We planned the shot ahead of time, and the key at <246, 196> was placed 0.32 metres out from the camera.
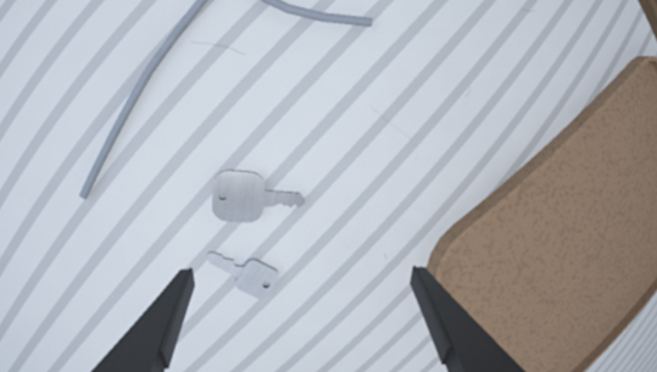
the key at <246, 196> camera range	0.32 metres.
